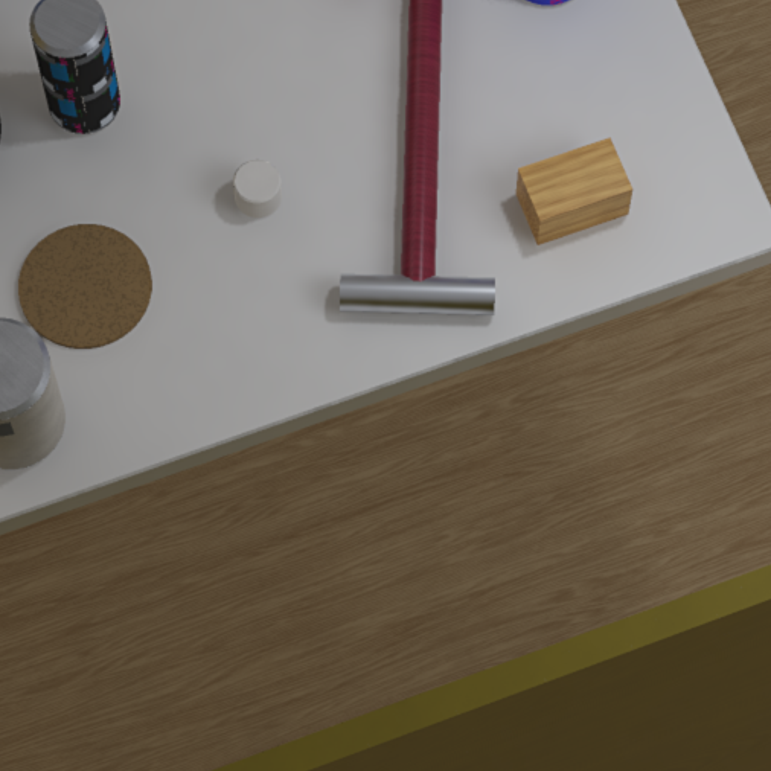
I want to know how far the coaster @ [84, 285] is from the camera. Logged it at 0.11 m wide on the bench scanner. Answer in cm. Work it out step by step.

Physical span = 11.0 cm (as stated)
Edge pixels: (19, 286), (151, 286)
Span in pixels = 151 - 19 = 132 px
Focal length ≈ 3050 px
Distance from the camera = focal length * physical span / span in pixels = 3050 * 11.0 / 132 = 254.2 cm
